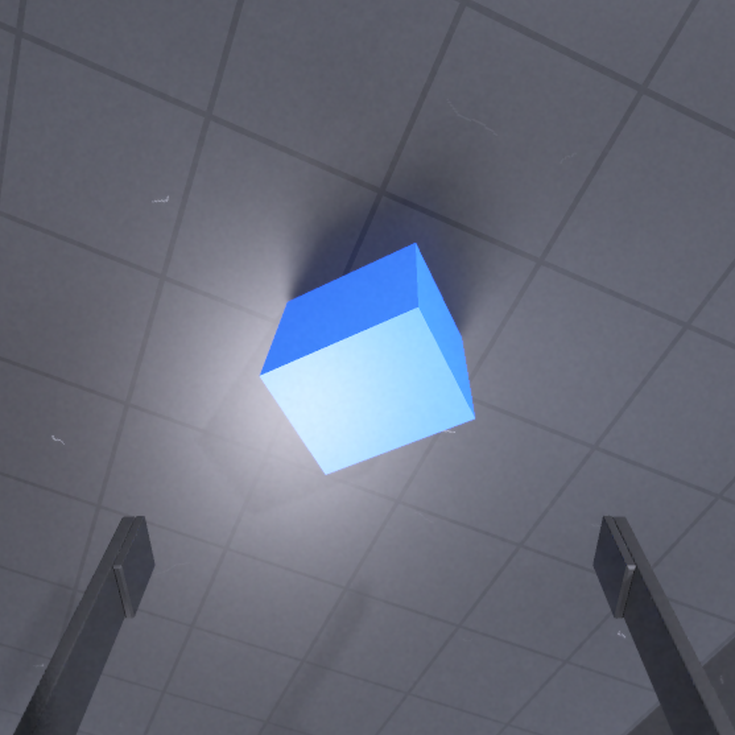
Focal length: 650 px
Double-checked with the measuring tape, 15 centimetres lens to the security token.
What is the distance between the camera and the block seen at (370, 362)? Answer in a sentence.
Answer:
Its depth is about 17.8 centimetres.
